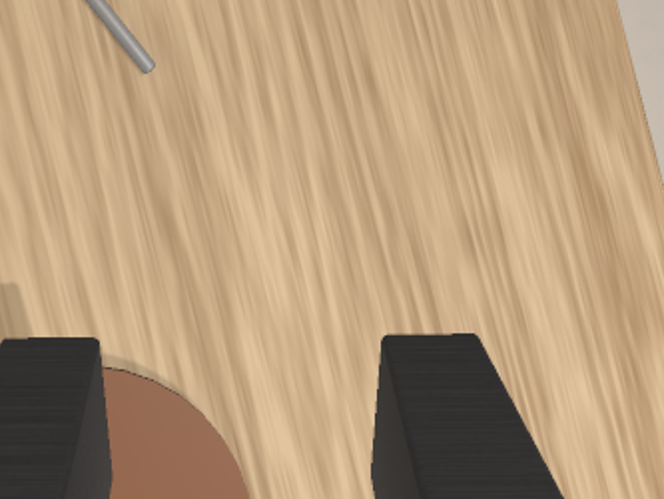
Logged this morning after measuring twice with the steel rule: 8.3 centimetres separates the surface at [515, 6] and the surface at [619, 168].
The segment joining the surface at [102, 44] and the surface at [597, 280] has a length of 22.8 centimetres.
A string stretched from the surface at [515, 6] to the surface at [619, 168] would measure 8.3 centimetres.
